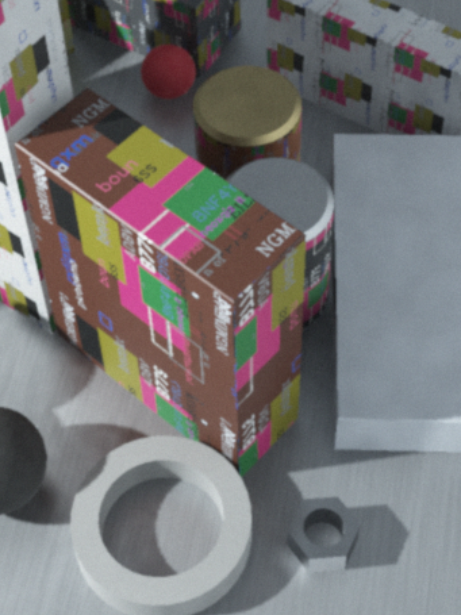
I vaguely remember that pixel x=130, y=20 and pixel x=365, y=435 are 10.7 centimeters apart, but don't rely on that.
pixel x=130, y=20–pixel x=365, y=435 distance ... 39.9 centimeters.
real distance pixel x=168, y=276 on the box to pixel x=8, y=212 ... 14.6 centimeters.
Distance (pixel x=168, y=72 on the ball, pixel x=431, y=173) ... 22 centimeters.
